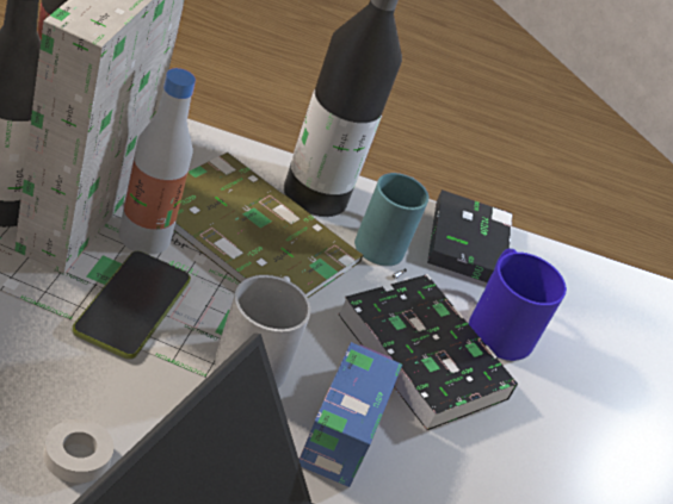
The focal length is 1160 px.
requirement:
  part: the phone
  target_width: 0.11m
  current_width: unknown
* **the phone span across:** 0.08m
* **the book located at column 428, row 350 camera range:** 1.36m
